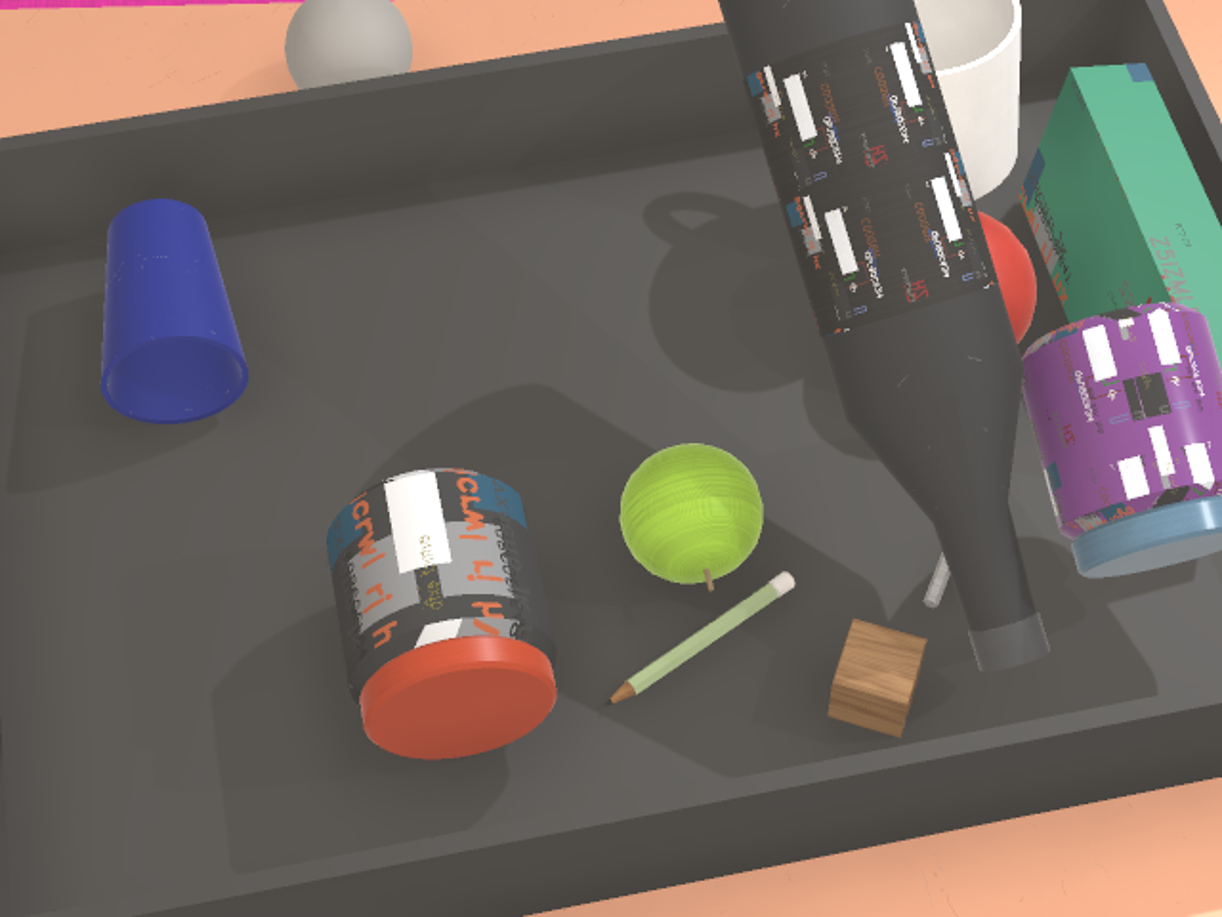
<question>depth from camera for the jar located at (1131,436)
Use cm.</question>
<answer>87 cm</answer>
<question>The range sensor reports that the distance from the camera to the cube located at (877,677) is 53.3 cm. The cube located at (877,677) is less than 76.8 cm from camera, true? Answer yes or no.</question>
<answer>yes</answer>
